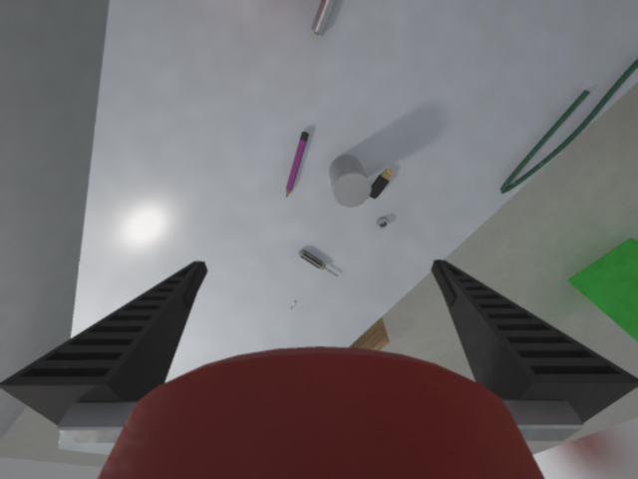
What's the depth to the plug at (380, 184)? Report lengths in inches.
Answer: 14.5in
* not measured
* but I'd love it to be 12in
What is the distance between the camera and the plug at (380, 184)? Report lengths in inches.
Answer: 14.5in
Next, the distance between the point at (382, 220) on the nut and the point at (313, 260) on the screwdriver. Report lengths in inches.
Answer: 5.1in
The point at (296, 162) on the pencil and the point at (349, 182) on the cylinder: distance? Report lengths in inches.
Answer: 3.3in
